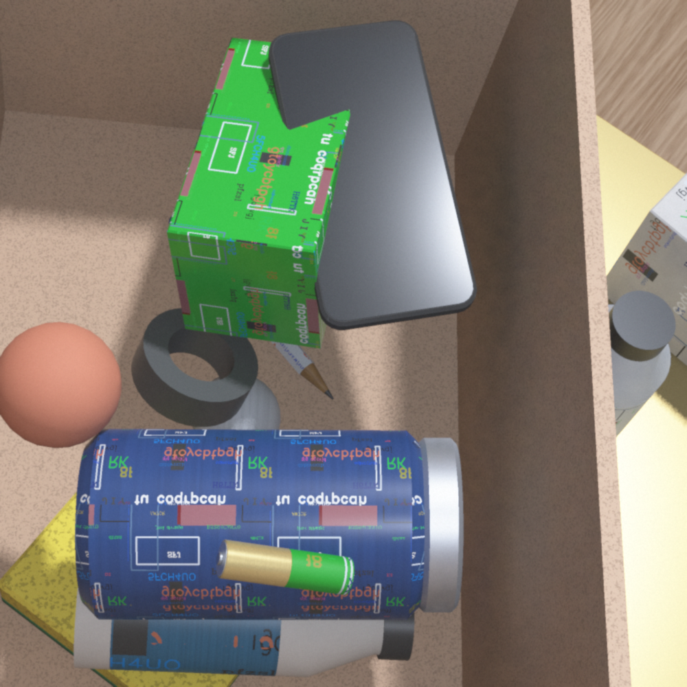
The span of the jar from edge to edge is 75 mm.
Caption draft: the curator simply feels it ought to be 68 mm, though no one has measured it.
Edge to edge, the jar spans 75 mm.
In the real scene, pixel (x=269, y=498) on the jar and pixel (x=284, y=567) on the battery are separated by 33 mm, point to point.
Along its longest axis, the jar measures 148 mm.
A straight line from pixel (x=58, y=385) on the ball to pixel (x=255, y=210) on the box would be 124 mm long.
